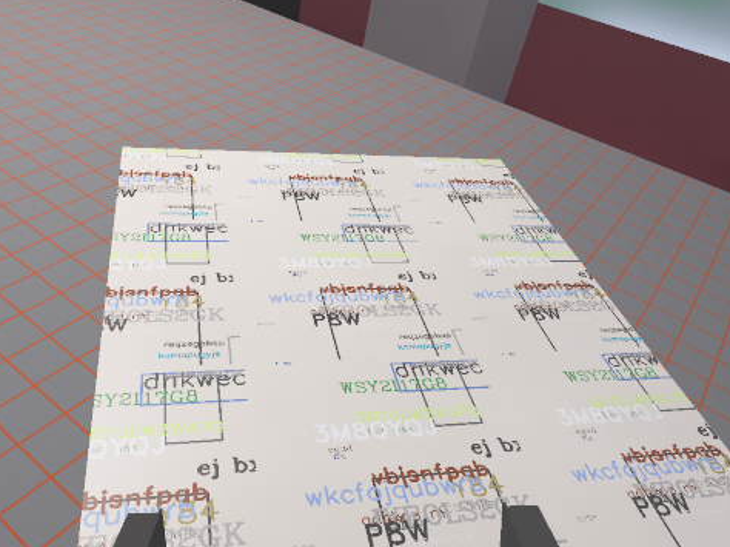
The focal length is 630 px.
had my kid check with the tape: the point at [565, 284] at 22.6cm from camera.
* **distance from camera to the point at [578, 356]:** 19.7cm
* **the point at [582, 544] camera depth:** 14.7cm
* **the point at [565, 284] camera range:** 22.6cm
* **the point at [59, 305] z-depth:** 17.3cm
